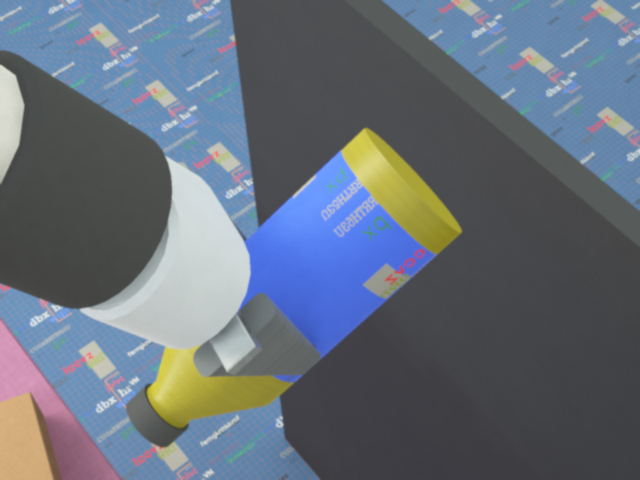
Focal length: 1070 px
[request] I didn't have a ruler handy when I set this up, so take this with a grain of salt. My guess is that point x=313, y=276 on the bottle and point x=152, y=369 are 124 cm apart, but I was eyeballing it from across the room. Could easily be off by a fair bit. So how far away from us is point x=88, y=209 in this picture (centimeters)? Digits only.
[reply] 36
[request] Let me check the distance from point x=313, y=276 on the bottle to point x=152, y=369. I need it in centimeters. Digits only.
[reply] 134.9
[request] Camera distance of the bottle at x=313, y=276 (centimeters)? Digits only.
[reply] 47.4
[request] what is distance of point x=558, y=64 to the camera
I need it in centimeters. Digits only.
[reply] 213.6
